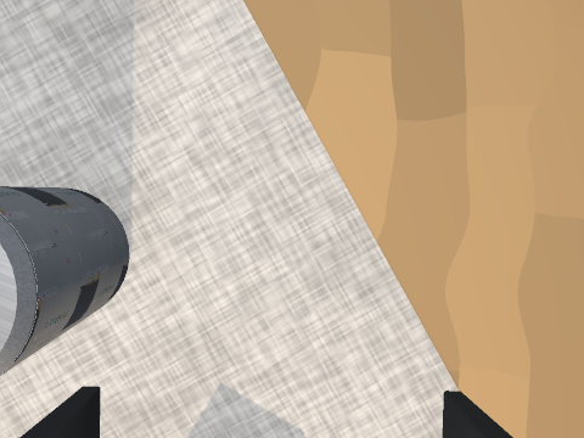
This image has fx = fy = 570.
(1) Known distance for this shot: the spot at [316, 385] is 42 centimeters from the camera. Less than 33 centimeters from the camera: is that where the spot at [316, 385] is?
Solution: Nope
